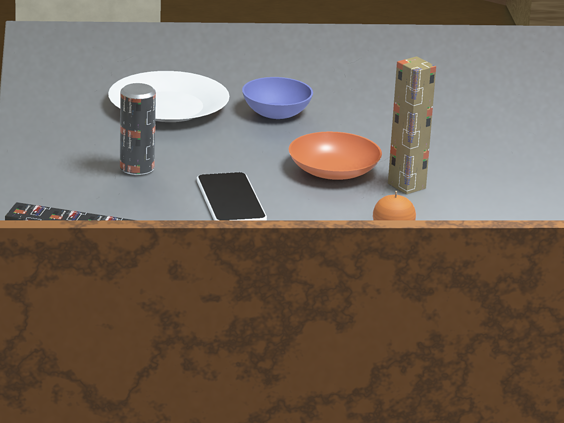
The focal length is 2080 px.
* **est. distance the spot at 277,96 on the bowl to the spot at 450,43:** 0.43 m
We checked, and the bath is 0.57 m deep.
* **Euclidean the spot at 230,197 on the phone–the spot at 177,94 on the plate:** 0.4 m
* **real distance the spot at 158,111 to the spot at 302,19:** 2.6 m
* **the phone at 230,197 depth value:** 3.09 m
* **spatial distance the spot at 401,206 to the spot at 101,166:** 0.49 m
